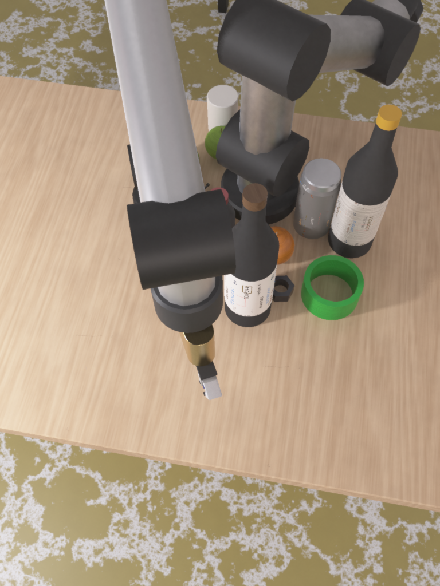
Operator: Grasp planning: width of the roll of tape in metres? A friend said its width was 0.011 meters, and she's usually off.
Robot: 0.092
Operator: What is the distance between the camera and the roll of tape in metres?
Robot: 1.022
